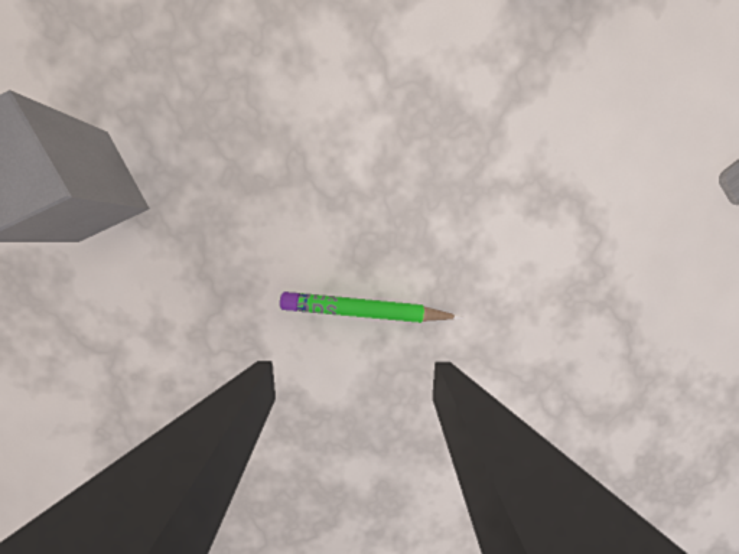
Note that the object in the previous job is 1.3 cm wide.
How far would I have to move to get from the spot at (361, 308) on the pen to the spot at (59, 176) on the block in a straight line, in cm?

12.6

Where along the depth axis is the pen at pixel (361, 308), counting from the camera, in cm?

14.1

